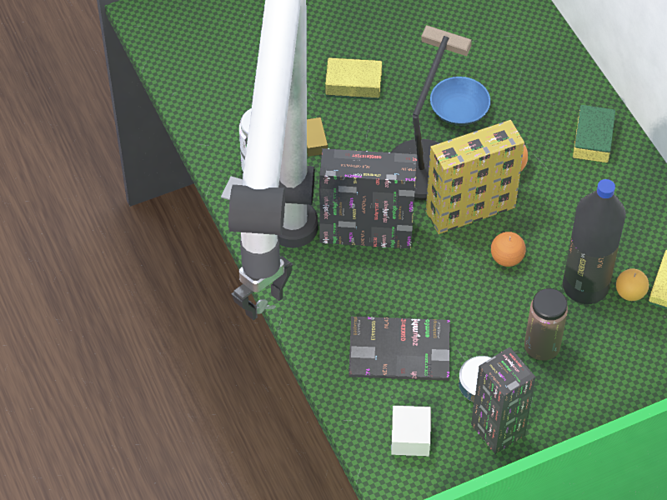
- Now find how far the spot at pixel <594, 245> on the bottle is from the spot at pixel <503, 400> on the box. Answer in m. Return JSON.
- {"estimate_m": 0.37}
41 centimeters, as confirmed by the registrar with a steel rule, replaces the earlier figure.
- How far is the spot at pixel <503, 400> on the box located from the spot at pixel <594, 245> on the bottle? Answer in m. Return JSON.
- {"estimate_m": 0.41}
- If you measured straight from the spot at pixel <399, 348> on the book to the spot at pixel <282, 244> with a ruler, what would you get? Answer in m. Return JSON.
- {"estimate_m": 0.36}
